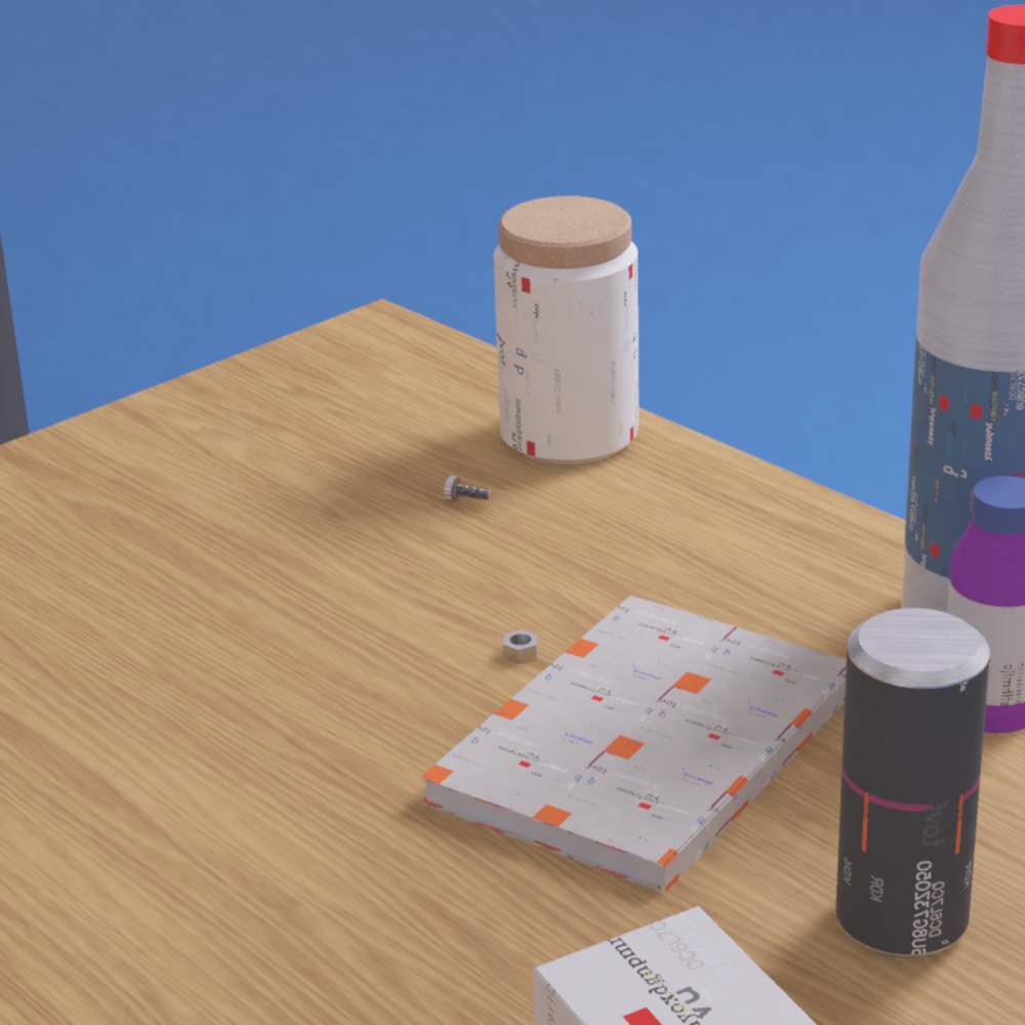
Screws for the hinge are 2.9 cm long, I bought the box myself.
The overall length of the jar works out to 14.7 cm.
